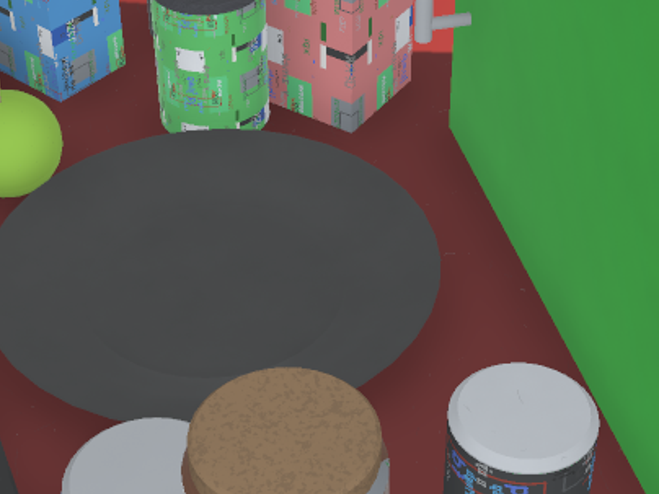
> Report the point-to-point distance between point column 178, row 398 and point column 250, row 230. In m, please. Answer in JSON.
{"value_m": 0.155}
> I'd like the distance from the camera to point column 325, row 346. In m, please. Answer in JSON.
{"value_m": 0.868}
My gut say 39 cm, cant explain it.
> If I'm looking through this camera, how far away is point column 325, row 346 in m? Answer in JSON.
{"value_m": 0.868}
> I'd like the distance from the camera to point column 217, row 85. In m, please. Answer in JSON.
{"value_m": 0.989}
